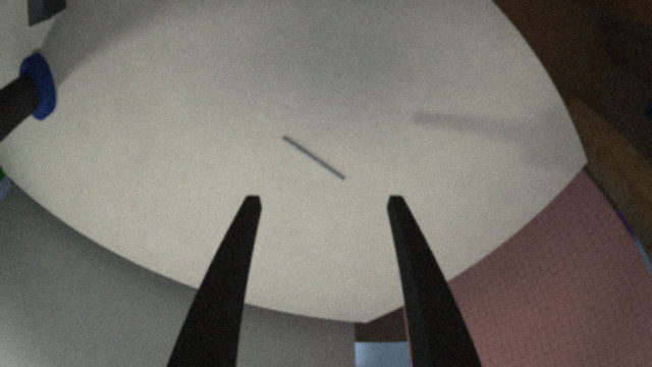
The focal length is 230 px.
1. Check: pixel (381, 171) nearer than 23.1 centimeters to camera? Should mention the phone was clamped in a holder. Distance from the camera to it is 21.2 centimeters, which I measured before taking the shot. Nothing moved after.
yes
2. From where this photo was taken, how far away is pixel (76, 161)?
~19.8 centimeters
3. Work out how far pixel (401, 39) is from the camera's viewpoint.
~13.4 centimeters
